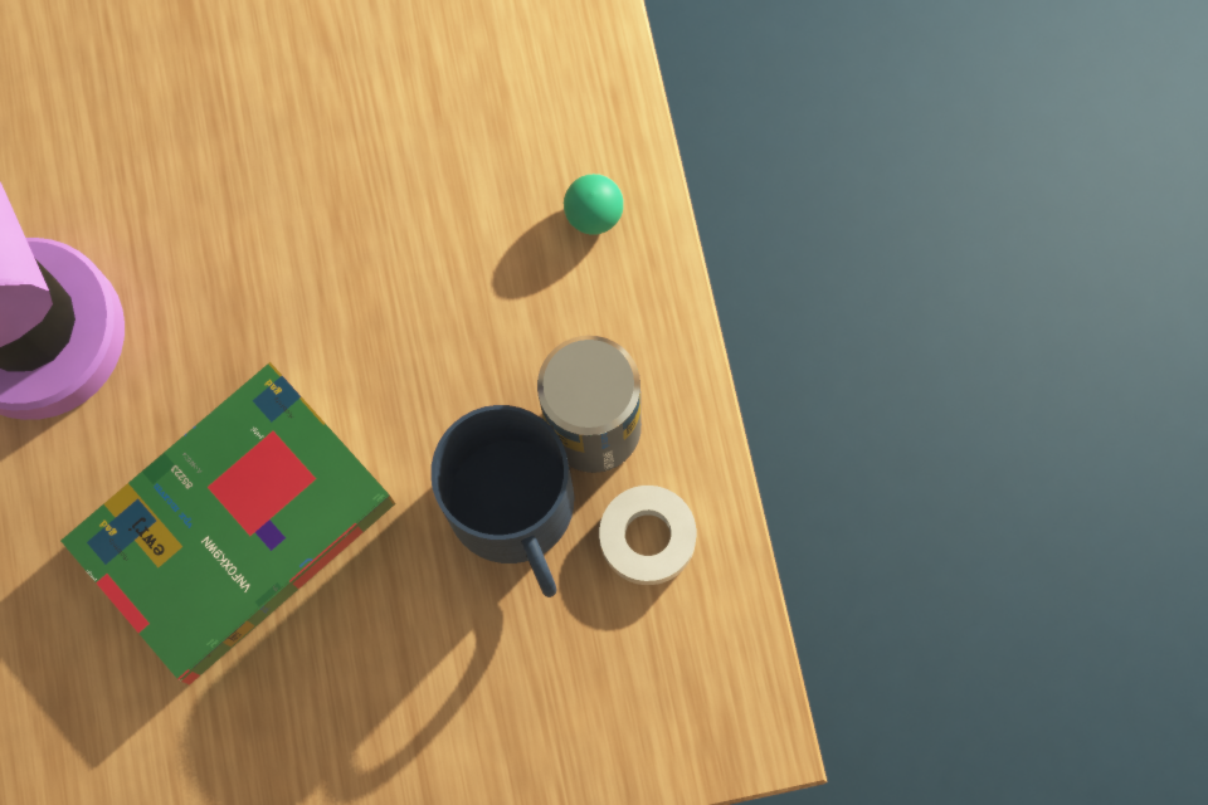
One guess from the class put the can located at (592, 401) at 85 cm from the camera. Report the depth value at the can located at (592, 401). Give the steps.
Physical size: about 6.2 cm
Opposite edges: (542, 406), (640, 402)
Apparent size = sqrt((640 - 542)^2 + (406 - 402)^2) = 98 px
Focal length: about 1880 px
Depth = focal length * physical size / apparent size = 1880 * 6.2 / 98 = 118.9 cm
